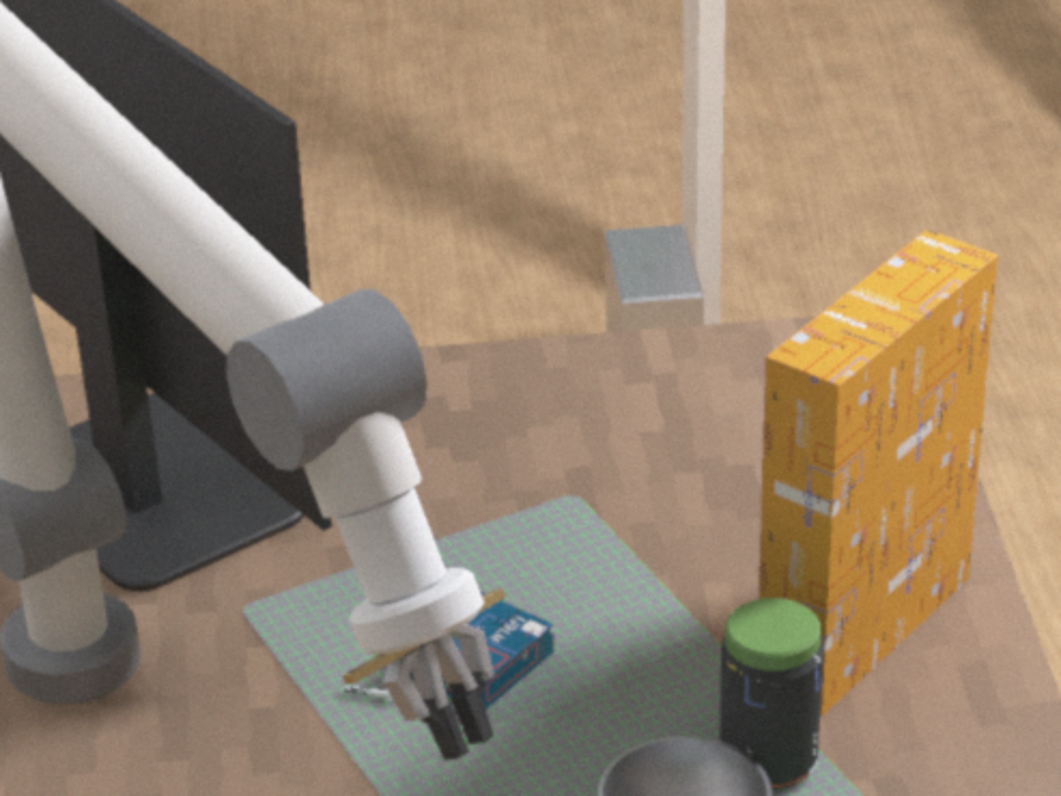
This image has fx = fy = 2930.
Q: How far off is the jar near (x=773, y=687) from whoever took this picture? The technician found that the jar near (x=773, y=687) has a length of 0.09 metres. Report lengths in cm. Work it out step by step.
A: Actual size = 9.0 cm (your figure)
Opposite edges: (768, 775), (774, 599)
Apparent size = sqrt((774 - 768)^2 + (775 - 599)^2) = 176 px
Depth = focal length * actual size / apparent size = 2930 * 9.0 / 176 = 149.8 cm
